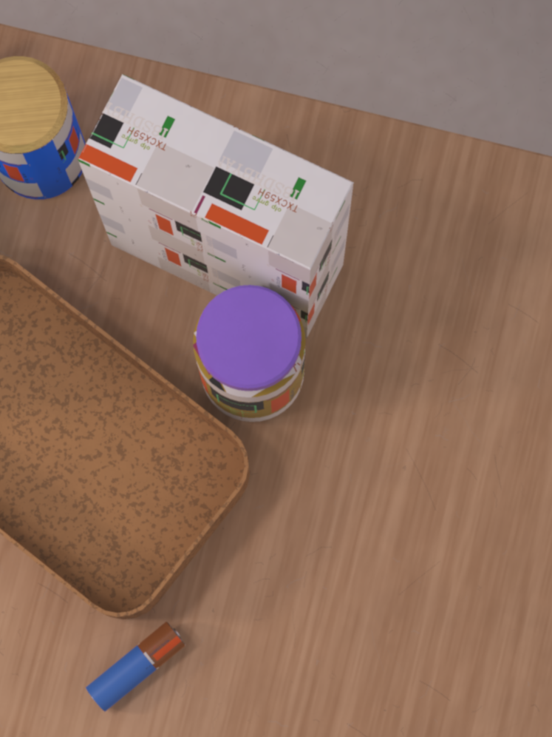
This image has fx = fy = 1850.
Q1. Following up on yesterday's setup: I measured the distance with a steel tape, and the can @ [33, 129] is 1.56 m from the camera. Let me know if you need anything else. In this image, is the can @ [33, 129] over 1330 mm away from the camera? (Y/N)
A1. Y.

